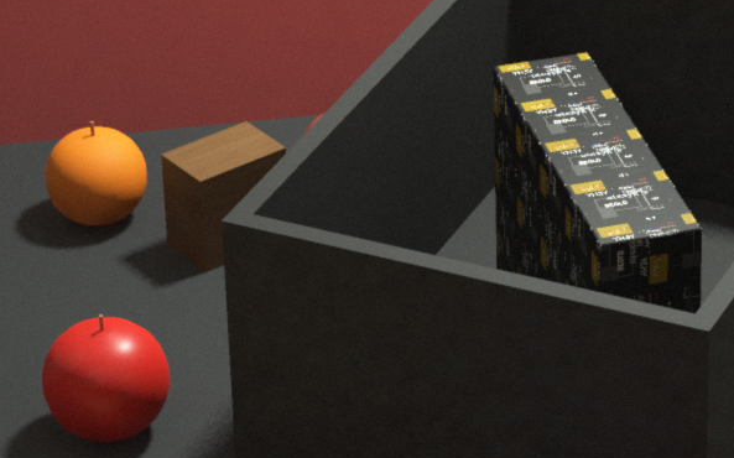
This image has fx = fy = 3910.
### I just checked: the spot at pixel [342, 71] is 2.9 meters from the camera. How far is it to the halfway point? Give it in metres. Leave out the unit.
1.45

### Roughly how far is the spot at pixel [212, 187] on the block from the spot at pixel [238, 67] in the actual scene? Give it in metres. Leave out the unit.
0.39

